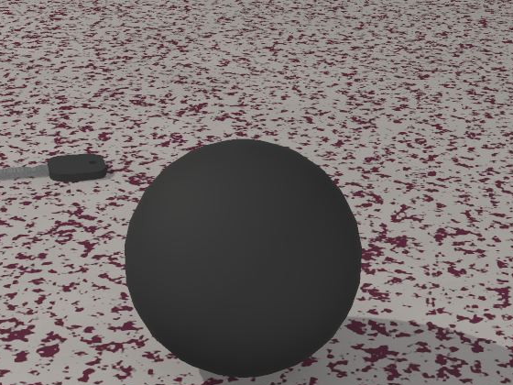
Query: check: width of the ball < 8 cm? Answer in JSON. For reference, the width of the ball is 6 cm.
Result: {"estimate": true}
